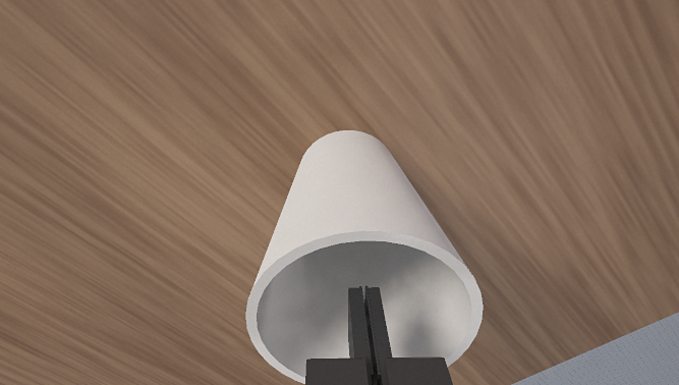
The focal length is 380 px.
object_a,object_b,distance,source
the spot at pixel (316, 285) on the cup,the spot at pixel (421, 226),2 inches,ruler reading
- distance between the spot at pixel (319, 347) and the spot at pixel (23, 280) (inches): 6
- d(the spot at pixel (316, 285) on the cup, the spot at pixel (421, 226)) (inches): 2
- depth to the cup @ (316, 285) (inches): 4.6
